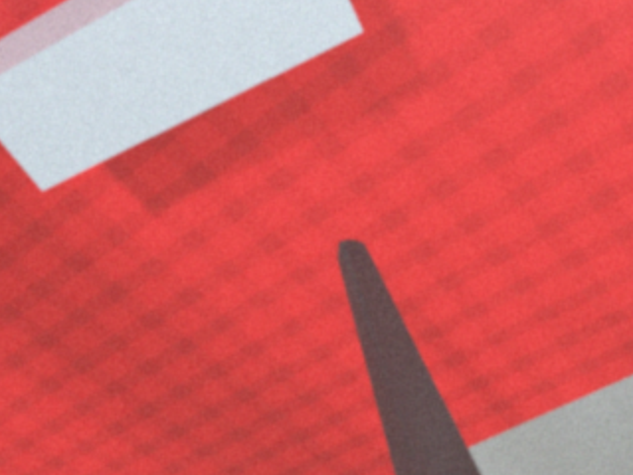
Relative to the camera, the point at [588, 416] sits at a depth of 79 inches.
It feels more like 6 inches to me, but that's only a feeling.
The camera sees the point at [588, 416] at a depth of 79 inches.
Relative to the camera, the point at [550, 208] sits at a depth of 14 inches.
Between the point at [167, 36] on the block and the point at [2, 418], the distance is 12 inches.
